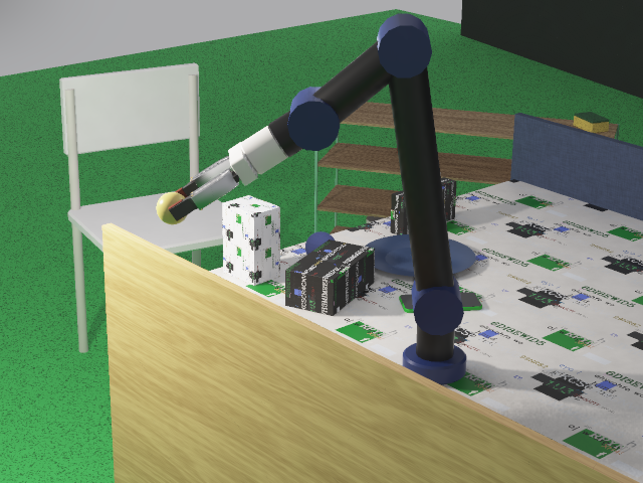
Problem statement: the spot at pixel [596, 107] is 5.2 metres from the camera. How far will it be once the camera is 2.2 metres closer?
That comes to 3 metres.
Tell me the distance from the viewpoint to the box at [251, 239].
The depth is 2.07 metres.
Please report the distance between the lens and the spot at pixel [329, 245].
That's 2.1 metres.
